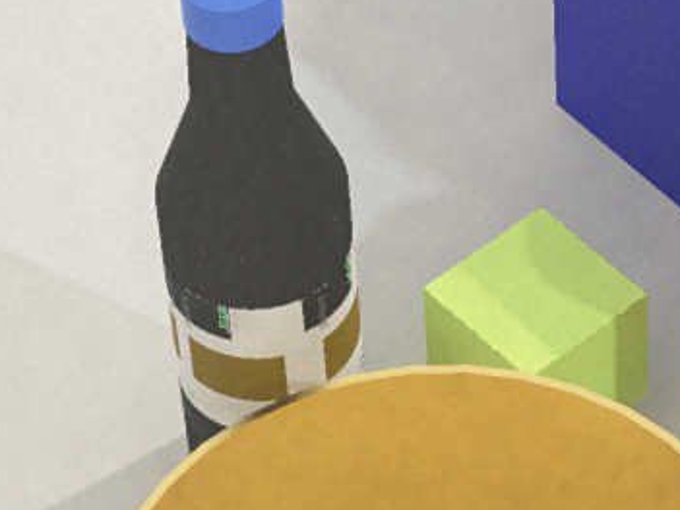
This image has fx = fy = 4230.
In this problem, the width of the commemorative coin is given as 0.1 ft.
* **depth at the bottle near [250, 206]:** 4.2 ft.
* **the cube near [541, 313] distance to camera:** 4.5 ft.
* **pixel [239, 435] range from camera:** 4.2 ft.
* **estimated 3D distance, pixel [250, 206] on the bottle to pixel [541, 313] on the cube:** 0.5 ft.
